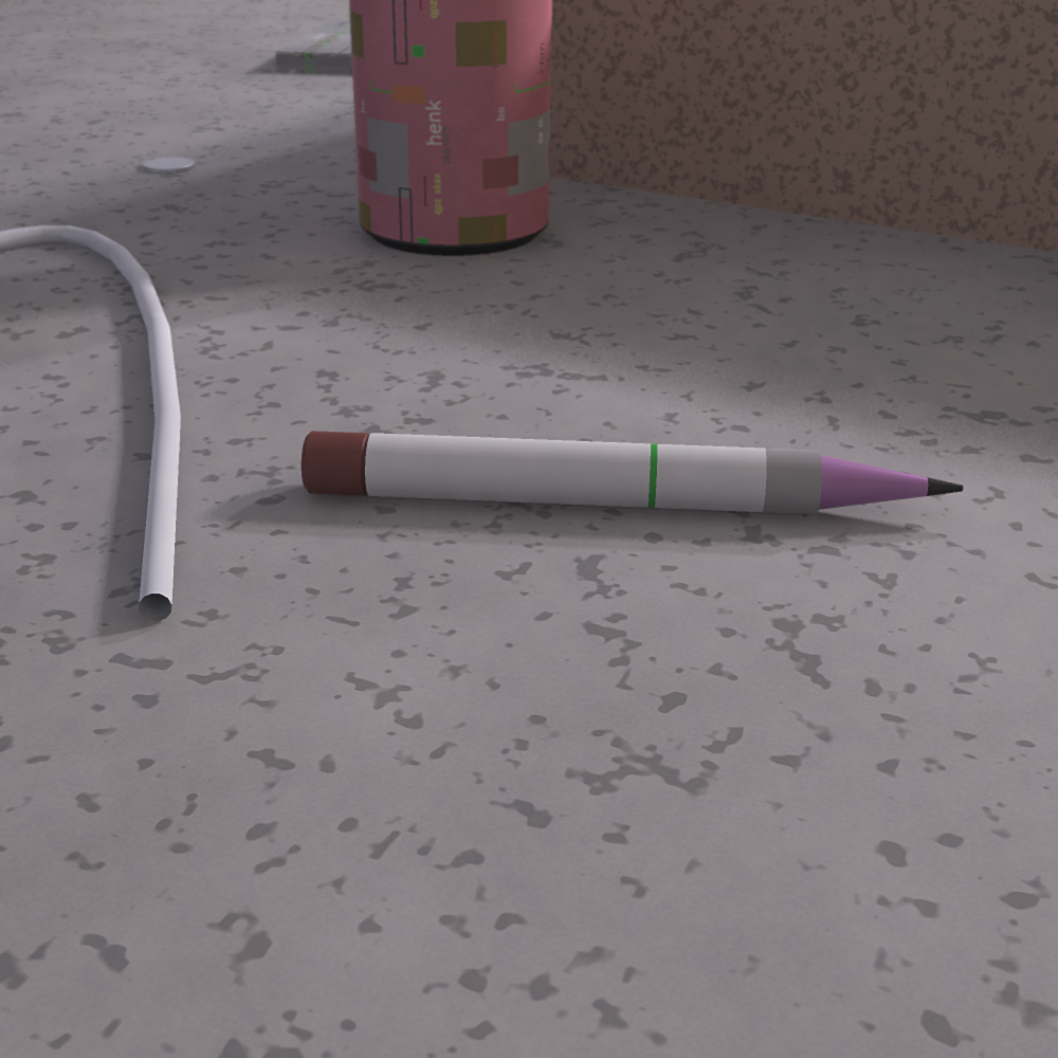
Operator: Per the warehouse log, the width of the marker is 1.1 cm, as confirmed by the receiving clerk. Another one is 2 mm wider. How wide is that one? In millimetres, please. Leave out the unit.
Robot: 13
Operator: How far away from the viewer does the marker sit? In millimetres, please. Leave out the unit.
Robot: 253
